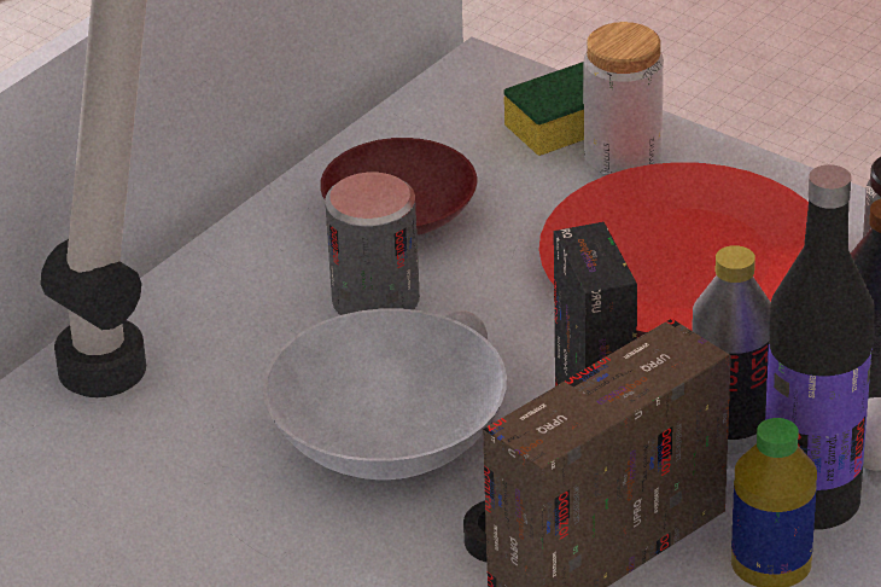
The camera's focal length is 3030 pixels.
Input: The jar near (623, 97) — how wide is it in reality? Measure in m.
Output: 0.07 m.
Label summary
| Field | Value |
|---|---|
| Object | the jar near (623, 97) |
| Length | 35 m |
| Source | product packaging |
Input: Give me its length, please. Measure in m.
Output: That 35 m doesn't fit this picture. I'd estimate 0.13 m.
